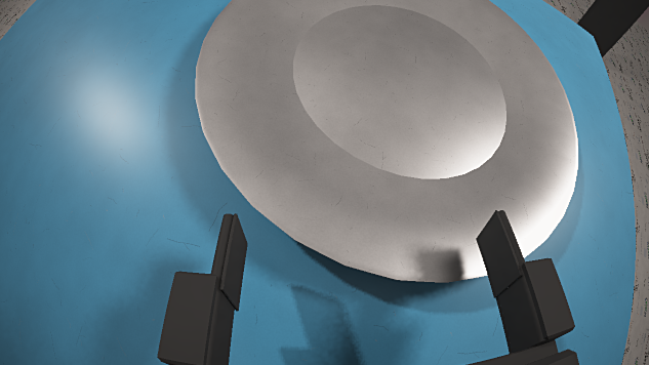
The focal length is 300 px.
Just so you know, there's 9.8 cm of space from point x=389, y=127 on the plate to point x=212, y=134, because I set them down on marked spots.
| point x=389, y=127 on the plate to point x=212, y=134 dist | 9.8 cm |
